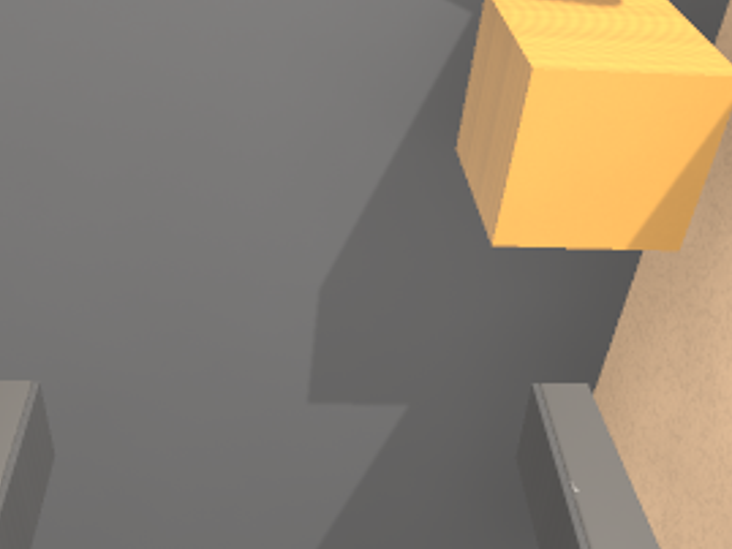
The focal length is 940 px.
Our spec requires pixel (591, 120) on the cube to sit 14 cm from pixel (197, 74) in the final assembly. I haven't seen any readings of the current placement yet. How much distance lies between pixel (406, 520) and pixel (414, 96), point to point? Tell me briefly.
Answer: Between pixel (406, 520) and pixel (414, 96), the distance is 12.4 cm.
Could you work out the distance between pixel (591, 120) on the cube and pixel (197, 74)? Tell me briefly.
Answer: Going straight from pixel (591, 120) on the cube to pixel (197, 74) covers 7 cm.
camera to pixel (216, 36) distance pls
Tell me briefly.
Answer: Along the camera's viewing axis, pixel (216, 36) is 16.4 cm out.
